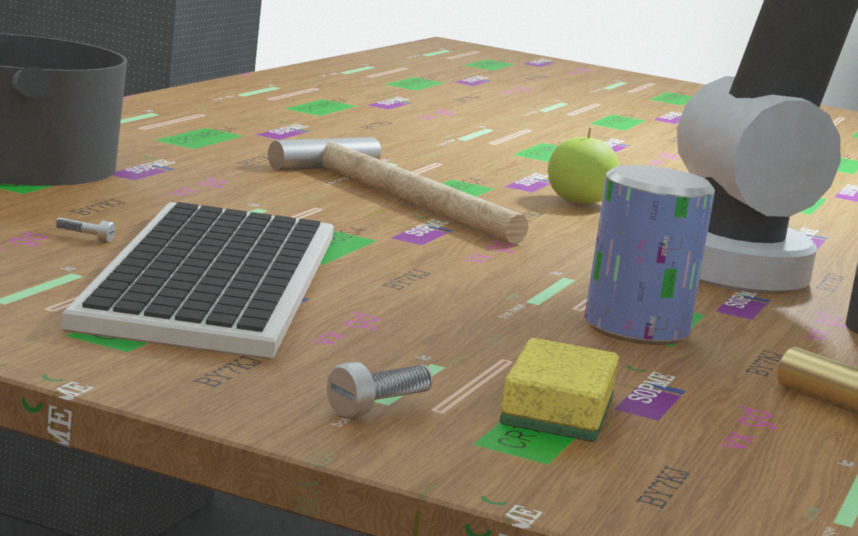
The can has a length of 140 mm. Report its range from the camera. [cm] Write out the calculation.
Physical size ≈ 14.0 cm (as stated)
Opposite edges: (633, 342), (663, 167)
Size in the image = sqrt((663 - 633)^2 + (342 - 167)^2) = 178 px
Focal length ≈ 1680 px
Distance = focal length * physical size / size in the image = 1680 * 14.0 / 178 = 132.1 cm
